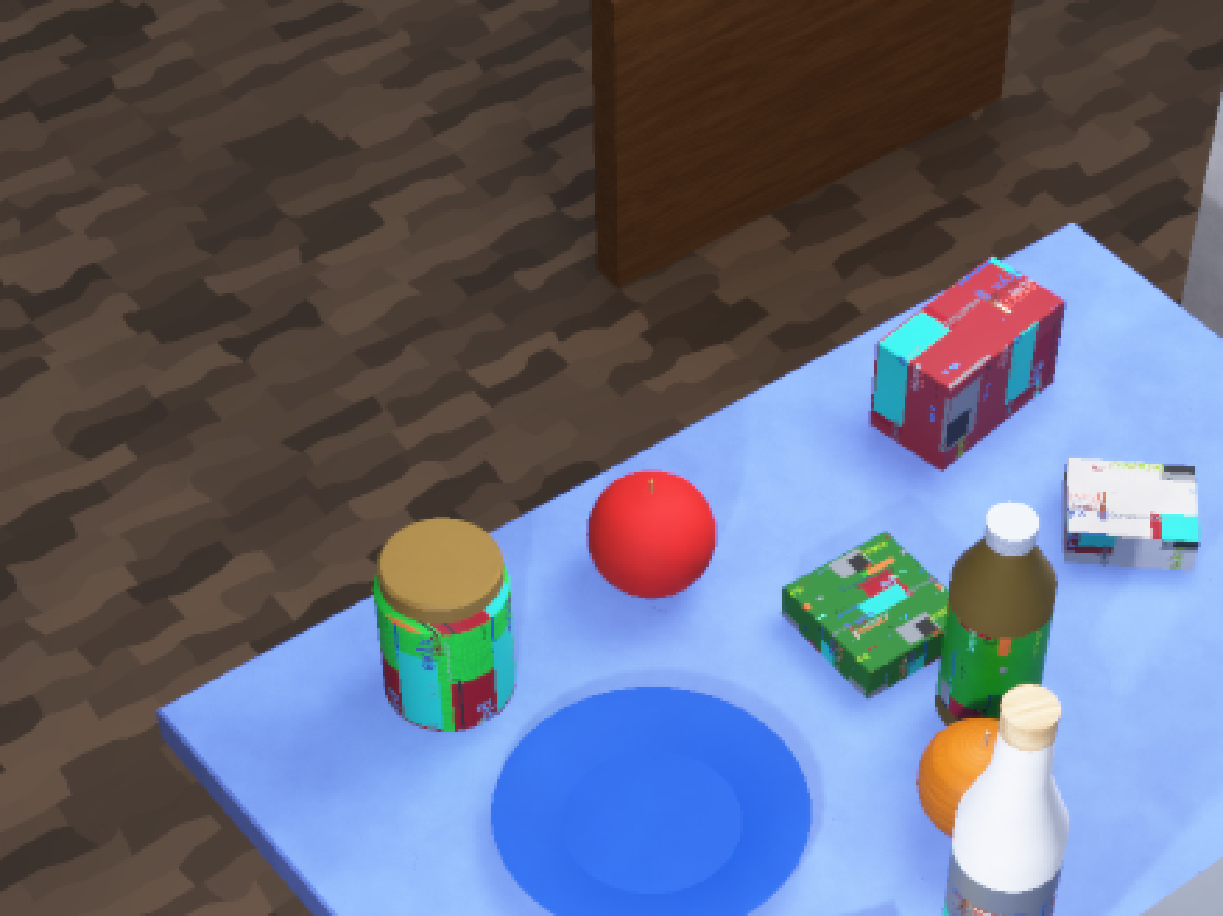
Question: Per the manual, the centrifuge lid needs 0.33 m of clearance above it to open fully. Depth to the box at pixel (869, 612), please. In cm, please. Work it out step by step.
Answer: Real span ≈ 9.0 cm
Opposite edges: (826, 564), (925, 662)
Apparent span = sqrt((925 - 826)^2 + (662 - 564)^2) = 139 px
Focal length ≈ 2750 px
Distance from the camera = focal length * real span / apparent span = 2750 * 9.0 / 139 = 178.1 cm
